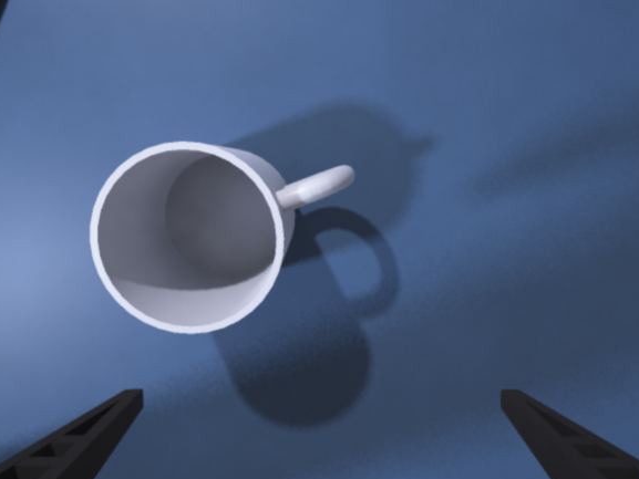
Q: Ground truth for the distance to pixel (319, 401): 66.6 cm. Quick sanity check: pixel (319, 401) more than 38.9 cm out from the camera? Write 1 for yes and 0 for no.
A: 1
